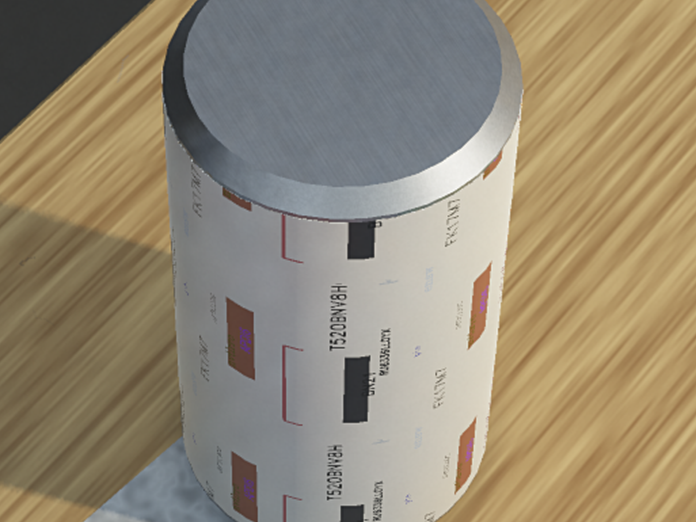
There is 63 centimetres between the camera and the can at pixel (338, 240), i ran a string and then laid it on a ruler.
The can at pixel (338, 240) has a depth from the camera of 63 centimetres.
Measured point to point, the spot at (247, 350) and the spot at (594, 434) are 14 centimetres apart.
